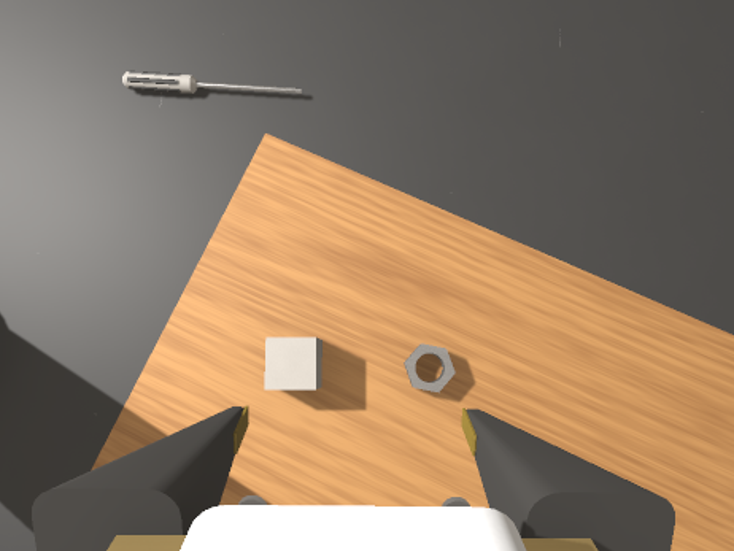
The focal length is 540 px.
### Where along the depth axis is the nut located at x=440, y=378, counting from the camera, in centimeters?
About 30.7 centimetres.

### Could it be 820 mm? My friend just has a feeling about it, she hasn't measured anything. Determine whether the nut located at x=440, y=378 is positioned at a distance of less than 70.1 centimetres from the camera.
Yes.

